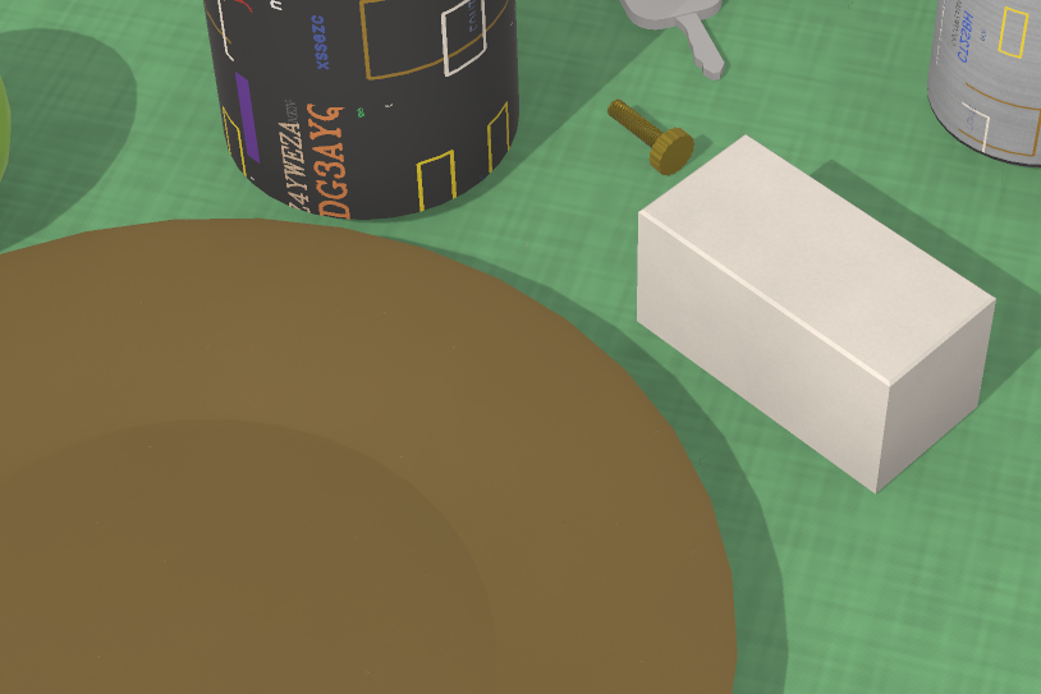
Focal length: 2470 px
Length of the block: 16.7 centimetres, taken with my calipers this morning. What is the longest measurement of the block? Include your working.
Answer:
Physical size ~ 16.7 cm (as stated)
No estimate is needed, so the answer is 16.7 cm.
